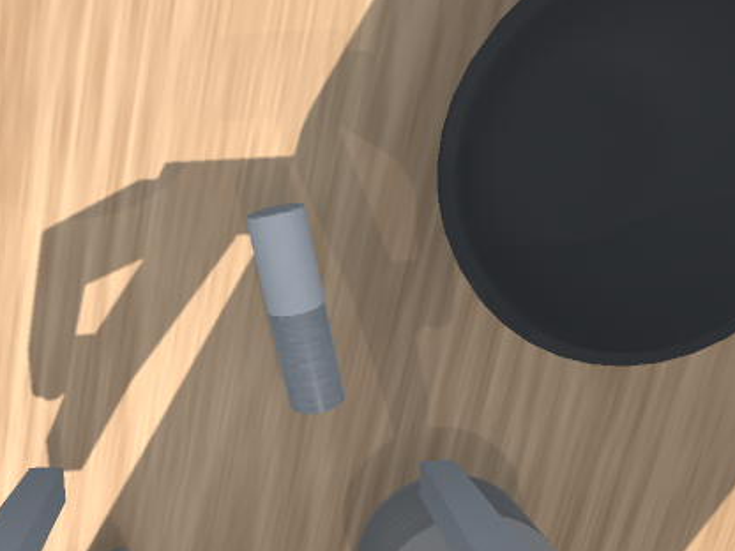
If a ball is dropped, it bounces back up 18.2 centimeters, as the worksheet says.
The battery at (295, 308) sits 12.9 centimeters from the camera.
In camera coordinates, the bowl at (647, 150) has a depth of 15.6 centimeters.
